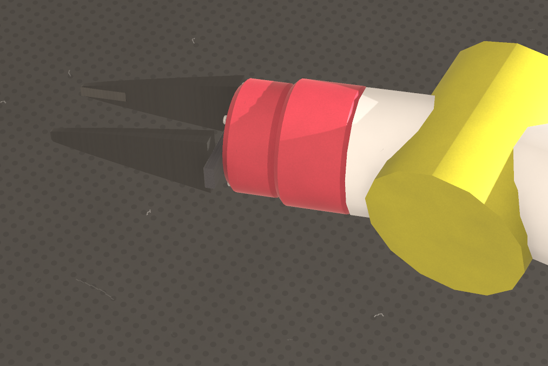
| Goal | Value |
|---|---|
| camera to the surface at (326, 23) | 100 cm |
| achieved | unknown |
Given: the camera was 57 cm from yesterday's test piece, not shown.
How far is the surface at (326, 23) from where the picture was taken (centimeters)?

approx. 137 cm

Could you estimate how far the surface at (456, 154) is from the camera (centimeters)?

approx. 89 cm

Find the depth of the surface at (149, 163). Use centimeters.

approx. 96 cm

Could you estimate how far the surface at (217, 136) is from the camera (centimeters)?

approx. 131 cm

